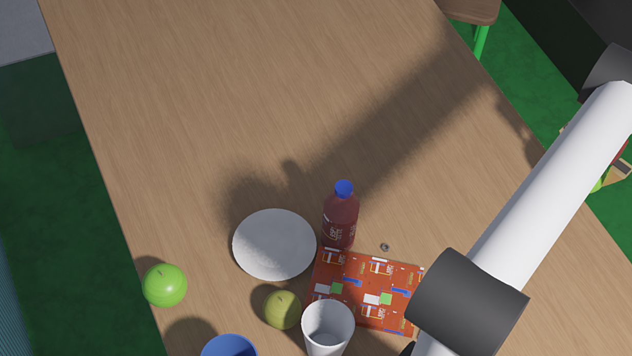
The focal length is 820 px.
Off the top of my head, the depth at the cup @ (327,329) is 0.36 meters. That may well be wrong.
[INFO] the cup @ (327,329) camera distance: 1.37 meters.
